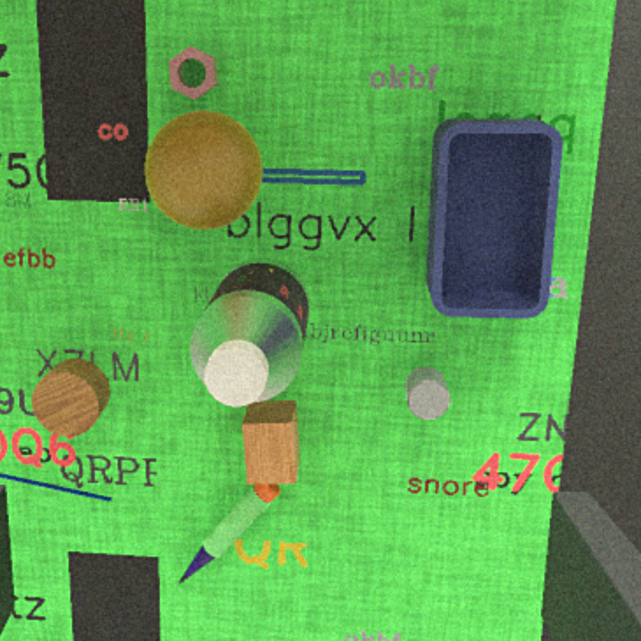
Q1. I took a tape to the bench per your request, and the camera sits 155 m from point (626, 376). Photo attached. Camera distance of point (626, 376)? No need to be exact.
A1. I think there's been a mix-up: it looks like 155 centimeters, not 155 m.

